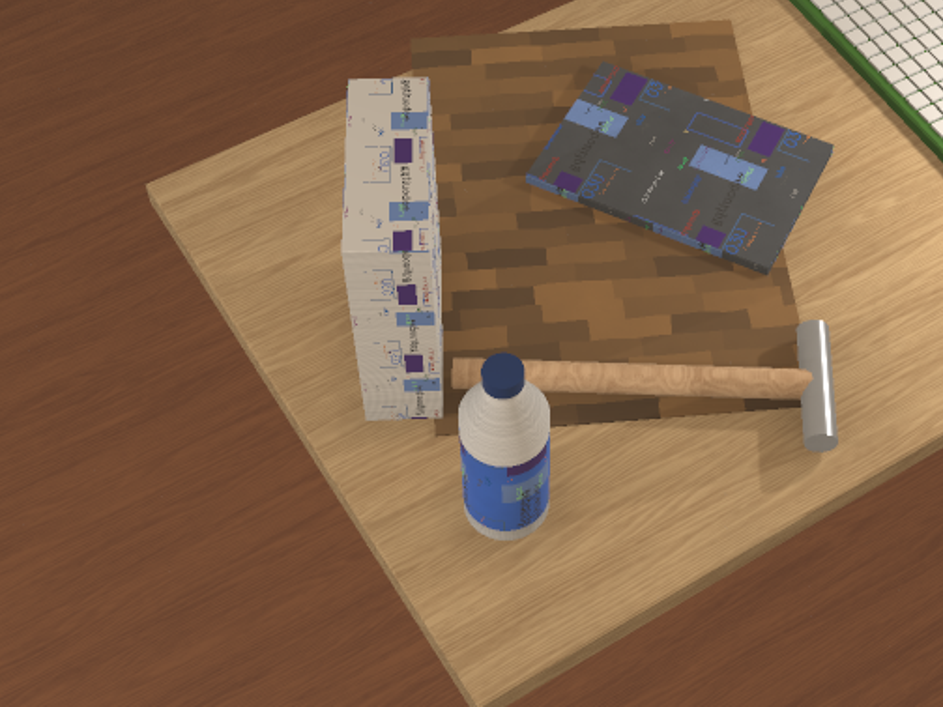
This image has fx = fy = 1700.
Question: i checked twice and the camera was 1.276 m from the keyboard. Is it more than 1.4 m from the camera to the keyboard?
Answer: No

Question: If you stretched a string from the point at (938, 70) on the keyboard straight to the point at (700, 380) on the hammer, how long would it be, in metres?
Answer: 0.346 m

